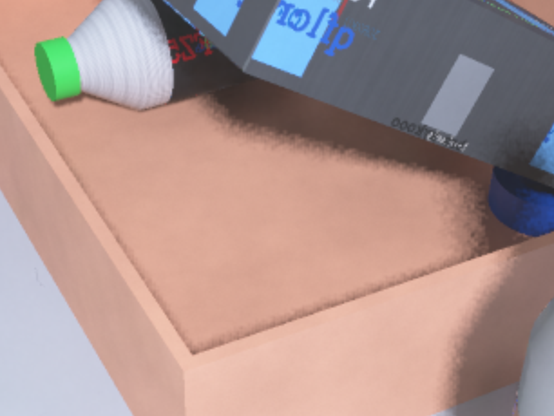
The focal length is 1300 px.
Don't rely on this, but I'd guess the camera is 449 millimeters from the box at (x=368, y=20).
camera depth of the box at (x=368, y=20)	477 millimeters
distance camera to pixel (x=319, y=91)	482 millimeters
